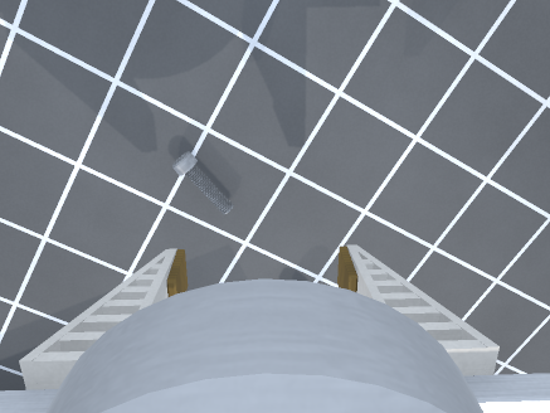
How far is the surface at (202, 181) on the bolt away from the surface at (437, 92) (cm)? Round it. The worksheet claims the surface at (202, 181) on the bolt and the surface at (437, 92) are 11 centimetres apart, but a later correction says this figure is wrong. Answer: 8 centimetres.
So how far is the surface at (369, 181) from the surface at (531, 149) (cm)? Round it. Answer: 6 centimetres.
